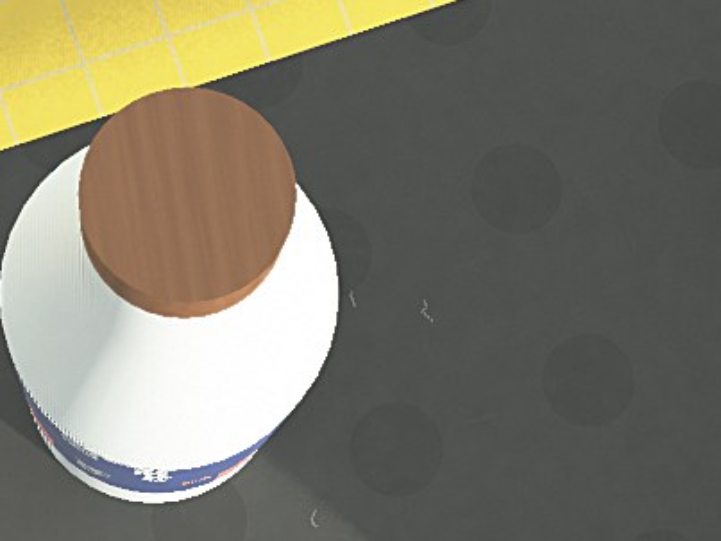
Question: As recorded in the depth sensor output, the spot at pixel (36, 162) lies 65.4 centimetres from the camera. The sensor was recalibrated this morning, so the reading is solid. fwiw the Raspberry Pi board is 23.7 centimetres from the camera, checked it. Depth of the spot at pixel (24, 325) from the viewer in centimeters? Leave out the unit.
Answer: 46.8

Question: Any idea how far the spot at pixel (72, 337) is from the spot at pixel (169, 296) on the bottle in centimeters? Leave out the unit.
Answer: 8.2

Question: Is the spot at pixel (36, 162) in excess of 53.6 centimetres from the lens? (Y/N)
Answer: Y

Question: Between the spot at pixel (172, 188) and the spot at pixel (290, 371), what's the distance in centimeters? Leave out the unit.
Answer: 10.4

